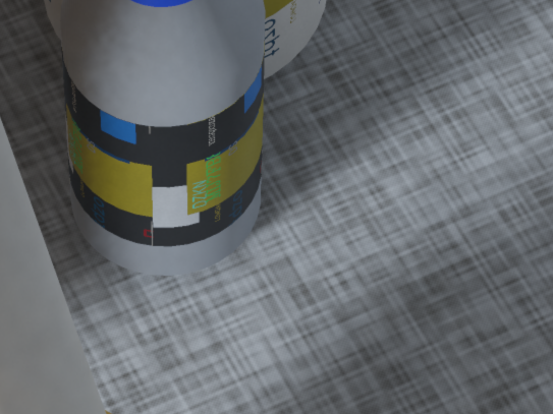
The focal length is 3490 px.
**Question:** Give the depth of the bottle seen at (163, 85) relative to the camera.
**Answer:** The bottle seen at (163, 85) sits about 88.2 centimeters away.

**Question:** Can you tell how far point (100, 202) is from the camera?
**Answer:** I'd estimate 93.5 centimeters.

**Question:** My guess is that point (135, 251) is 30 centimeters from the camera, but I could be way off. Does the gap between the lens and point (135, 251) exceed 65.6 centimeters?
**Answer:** Yes

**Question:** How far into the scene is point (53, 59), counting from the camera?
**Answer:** Maybe 99.3 centimeters.

